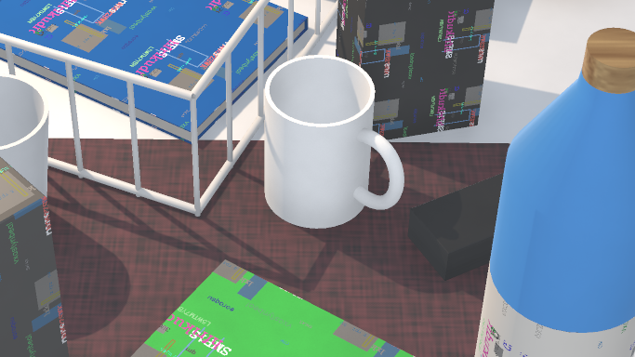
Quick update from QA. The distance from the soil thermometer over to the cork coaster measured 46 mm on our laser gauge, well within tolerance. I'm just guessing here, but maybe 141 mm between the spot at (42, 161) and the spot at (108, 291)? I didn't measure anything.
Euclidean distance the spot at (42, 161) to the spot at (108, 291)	98 mm
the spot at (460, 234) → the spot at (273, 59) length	251 mm
